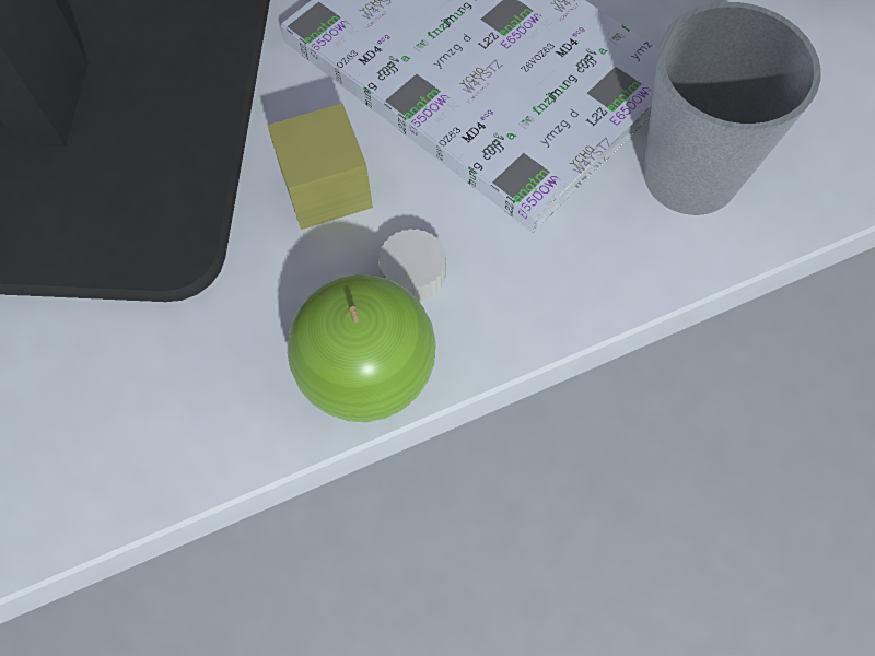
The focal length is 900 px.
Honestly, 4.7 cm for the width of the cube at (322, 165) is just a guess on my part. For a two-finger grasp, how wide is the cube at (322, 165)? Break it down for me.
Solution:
Depth: about 42.6 cm
Endpoints: (284, 177), (361, 153)
Apparent size = sqrt((361 - 284)^2 + (177 - 153)^2) = 81 px
Physical size = depth * apparent size / focal length = 42.6 * 81 / 900 = 3.8 cm
